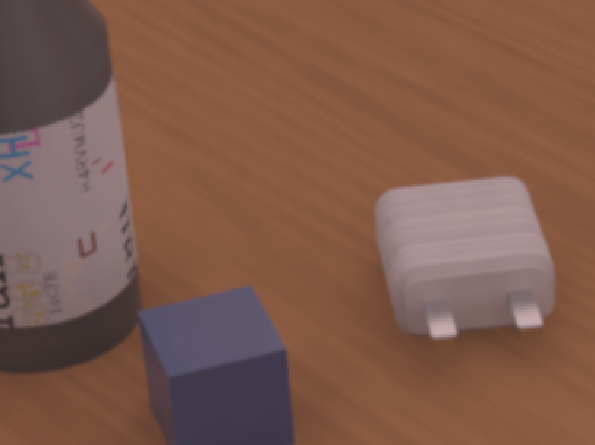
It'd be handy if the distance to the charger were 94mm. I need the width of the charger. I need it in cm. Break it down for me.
Depth ≈ 60.9 cm
Endpoints: (385, 272), (548, 253)
Size in pixels = √((548 − 385)² + (272 − 253)²) = 164 px
Focal length ≈ 2350 px
Real size = depth × size in pixels ÷ focal length = 60.9 × 164 ÷ 2350 = 4.3 cm
